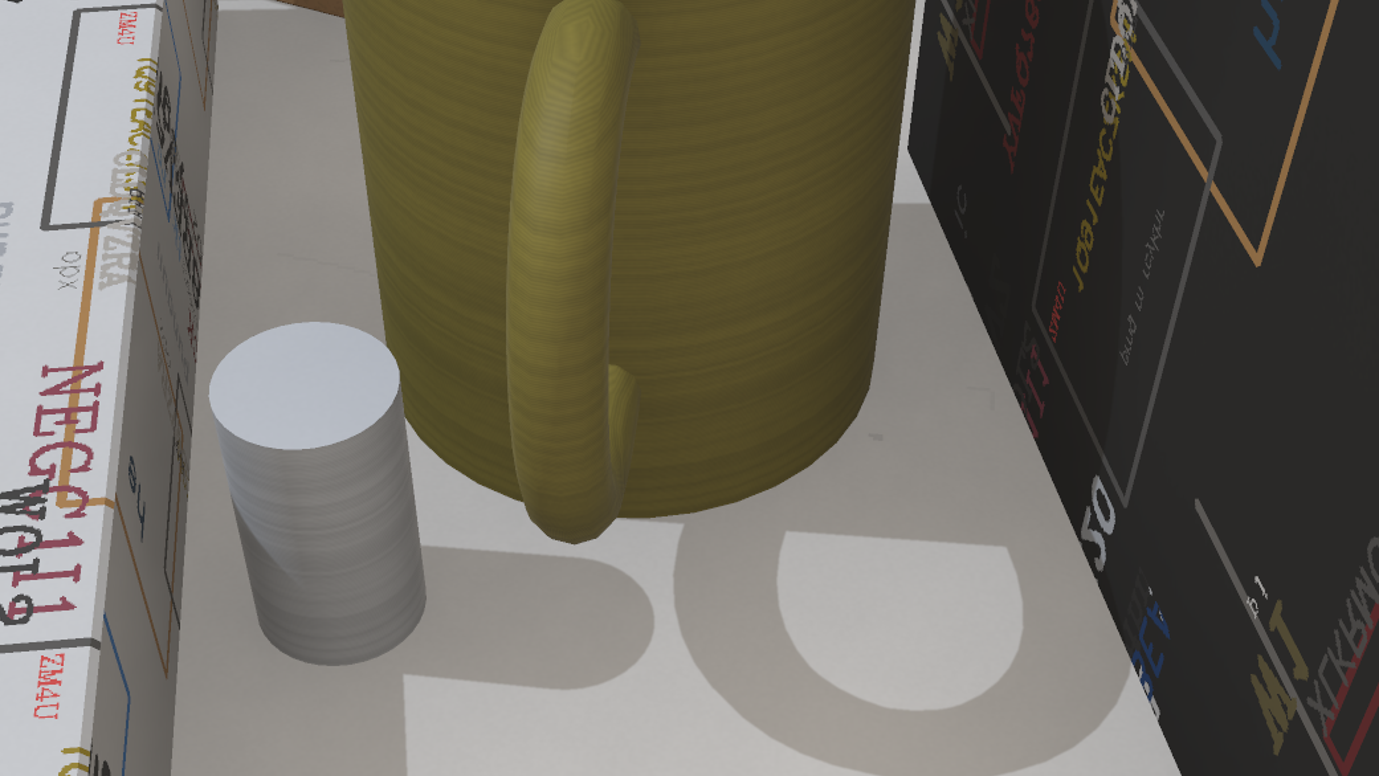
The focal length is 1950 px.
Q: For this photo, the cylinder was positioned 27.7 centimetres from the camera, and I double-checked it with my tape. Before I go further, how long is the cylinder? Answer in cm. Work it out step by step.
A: Depth ≈ 27.7 cm (your figure)
Edges: (290, 325), (365, 661)
Apparent size = √((365 − 290)² + (661 − 325)²) = 344 px
Actual size = depth × apparent size / focal length = 27.7 × 344 / 1950 = 4.9 cm
